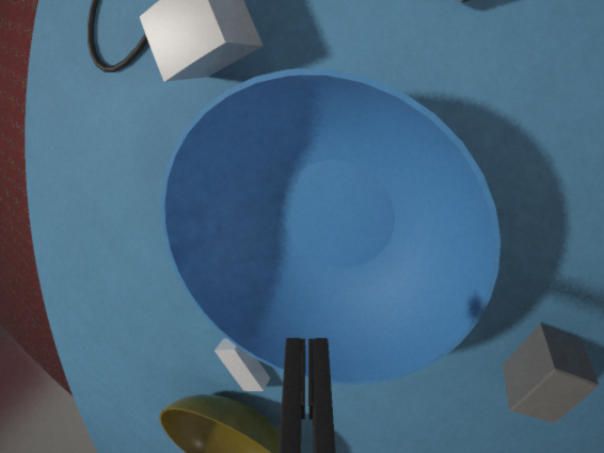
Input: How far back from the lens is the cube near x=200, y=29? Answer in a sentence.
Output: The depth is 0.164 m.
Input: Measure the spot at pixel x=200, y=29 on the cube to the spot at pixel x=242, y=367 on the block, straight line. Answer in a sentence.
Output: That's roughly 0.291 m.
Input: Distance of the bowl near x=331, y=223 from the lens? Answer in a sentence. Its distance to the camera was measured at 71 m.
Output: About 0.239 m, going by the photo. Is 71 m a typo?
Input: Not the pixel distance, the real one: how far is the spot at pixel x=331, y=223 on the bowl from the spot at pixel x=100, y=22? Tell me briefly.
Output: 0.266 m
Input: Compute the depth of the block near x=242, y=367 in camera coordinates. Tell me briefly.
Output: About 0.319 m from the camera.
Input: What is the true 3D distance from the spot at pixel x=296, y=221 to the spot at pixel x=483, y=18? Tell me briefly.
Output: Just about 0.183 m.
